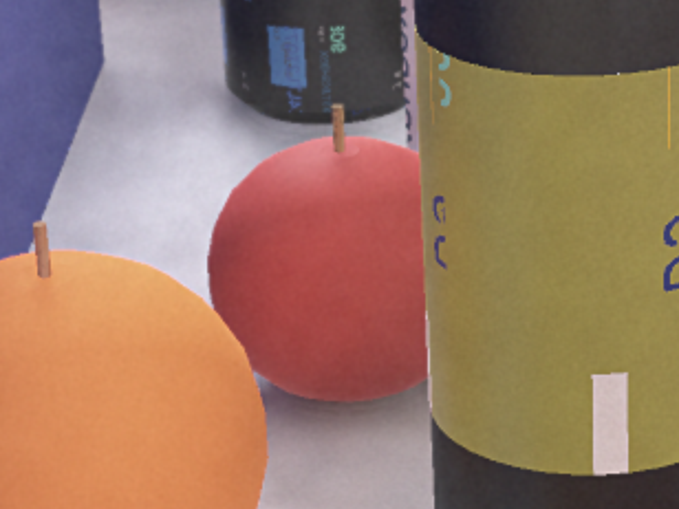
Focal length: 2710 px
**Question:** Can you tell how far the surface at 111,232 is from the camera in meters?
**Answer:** 0.691

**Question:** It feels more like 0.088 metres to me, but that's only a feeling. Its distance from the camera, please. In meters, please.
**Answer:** 0.691

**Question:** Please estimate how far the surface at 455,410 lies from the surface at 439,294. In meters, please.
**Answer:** 0.022

